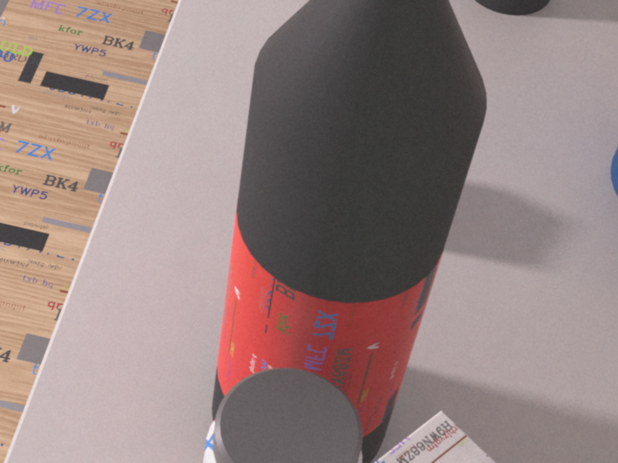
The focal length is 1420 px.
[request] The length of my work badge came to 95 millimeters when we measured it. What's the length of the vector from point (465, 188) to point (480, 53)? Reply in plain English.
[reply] In the real scene, point (465, 188) and point (480, 53) are separated by 115 millimeters, point to point.
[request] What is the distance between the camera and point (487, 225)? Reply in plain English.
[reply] The distance from the camera to point (487, 225) is 799 millimeters.
